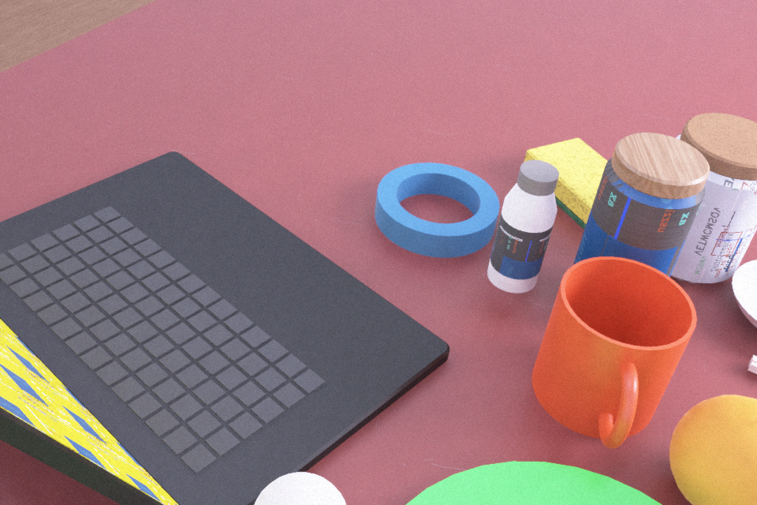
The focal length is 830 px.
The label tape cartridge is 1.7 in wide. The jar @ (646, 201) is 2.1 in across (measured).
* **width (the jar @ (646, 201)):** 2.1 in
